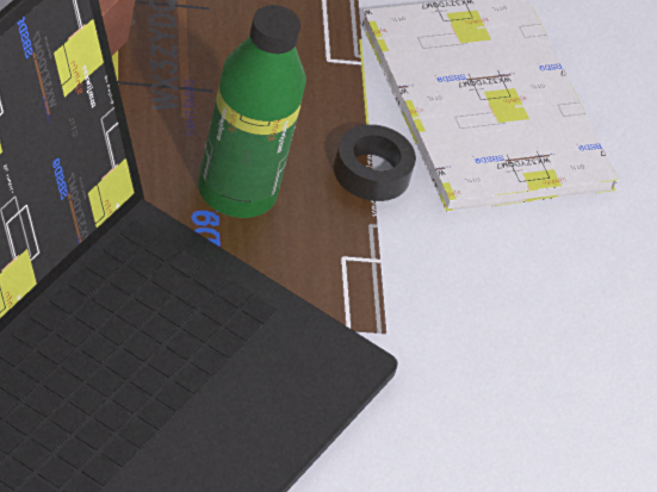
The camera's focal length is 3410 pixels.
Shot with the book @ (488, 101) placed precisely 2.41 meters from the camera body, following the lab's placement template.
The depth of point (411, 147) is 2.35 meters.
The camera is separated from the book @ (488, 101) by 2.41 meters.
